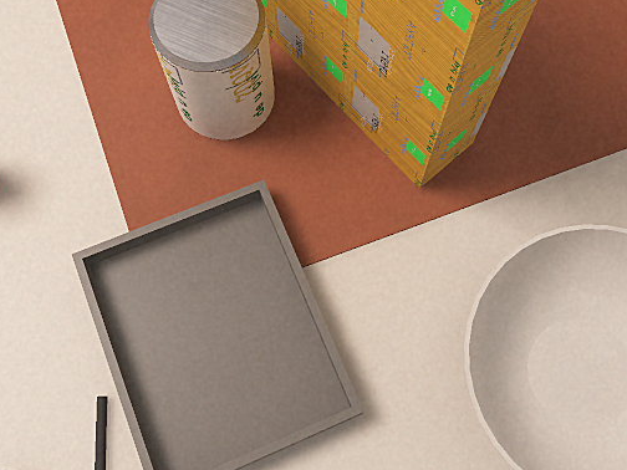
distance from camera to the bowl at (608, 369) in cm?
52.1
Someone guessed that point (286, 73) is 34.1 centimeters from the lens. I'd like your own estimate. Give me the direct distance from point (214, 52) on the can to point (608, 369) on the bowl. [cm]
33.7
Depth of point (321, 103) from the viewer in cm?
58.4
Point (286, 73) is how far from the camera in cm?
59.2
